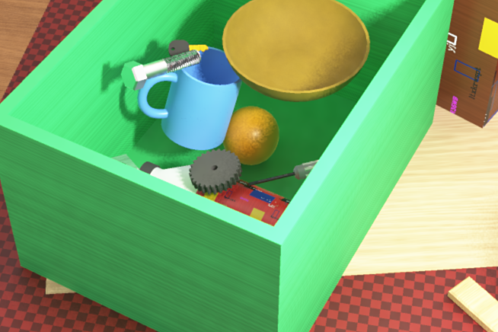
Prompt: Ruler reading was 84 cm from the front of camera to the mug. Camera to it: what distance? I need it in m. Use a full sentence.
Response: The z-distance from the camera to the mug is 0.84 m.

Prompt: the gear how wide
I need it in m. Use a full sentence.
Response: Width-wise, the gear comes in at 0.038 m.

